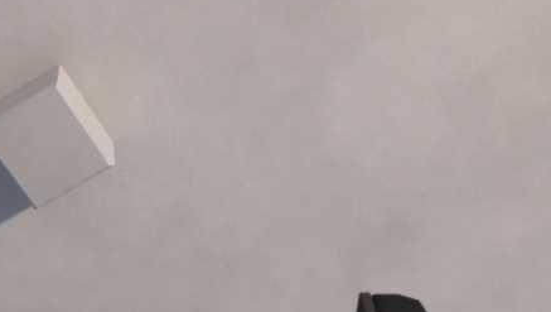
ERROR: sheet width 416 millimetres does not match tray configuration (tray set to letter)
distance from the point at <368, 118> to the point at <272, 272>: 74 millimetres
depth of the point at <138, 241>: 303 millimetres
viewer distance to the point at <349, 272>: 329 millimetres
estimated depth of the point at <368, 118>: 302 millimetres
